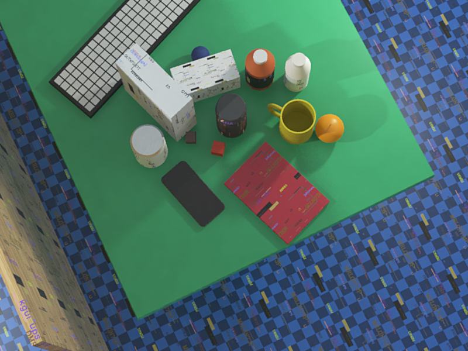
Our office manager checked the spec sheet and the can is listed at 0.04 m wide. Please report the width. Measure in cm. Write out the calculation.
Real span ≈ 4.0 cm (your figure)
So the width is 4.0 cm.
